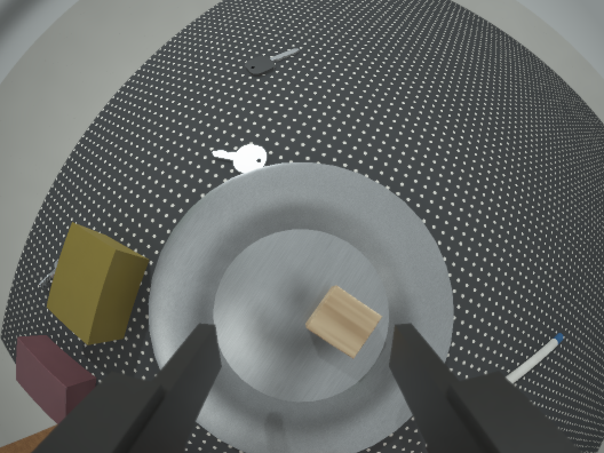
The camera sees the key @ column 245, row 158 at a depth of 191 mm.
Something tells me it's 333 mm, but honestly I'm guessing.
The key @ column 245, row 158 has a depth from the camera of 191 mm.
